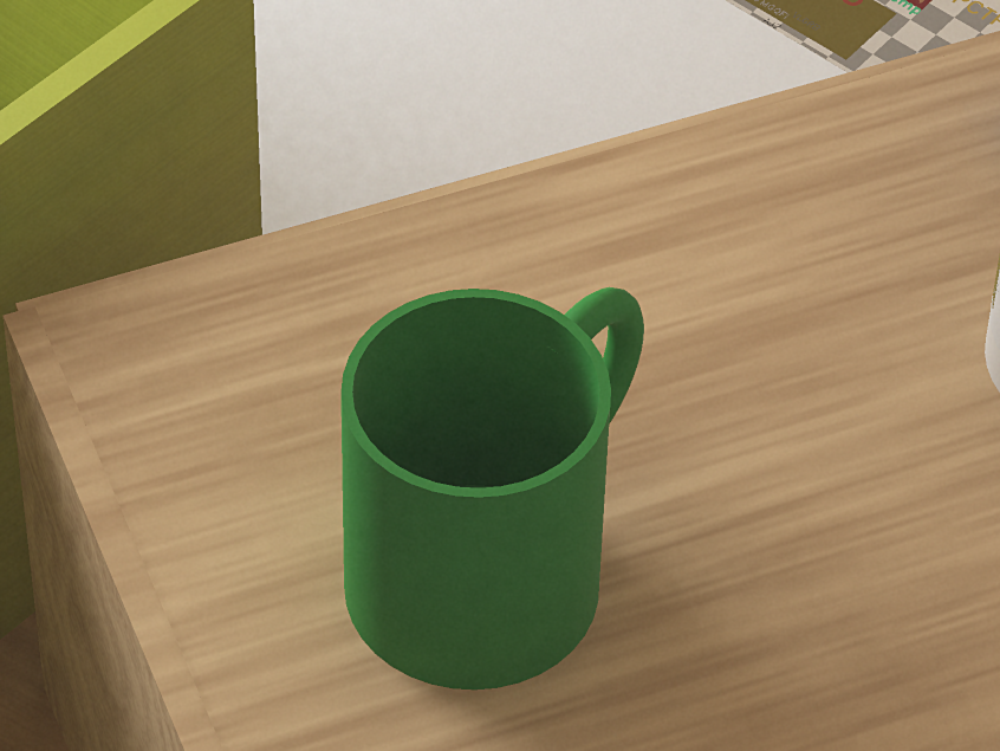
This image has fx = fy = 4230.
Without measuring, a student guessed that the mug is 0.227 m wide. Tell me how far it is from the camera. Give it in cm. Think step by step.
Actual span: about 6.9 cm
Edge pixels: (342, 490), (604, 487)
Span in the image = sqrt((604 - 342)^2 + (490 - 487)^2) = 262 px
Distance = focal length * actual span / span in the image = 4230 * 6.9 / 262 = 111.4 cm
